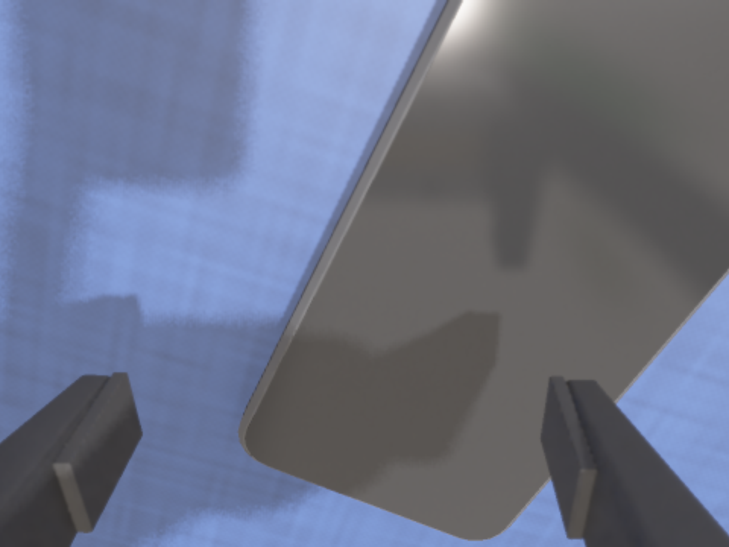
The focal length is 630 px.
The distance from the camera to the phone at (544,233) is 11.8 cm.
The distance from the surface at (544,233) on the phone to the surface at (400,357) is 4 cm.
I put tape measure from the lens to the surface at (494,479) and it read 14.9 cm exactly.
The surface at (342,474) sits 15.2 cm from the camera.
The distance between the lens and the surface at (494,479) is 14.9 cm.
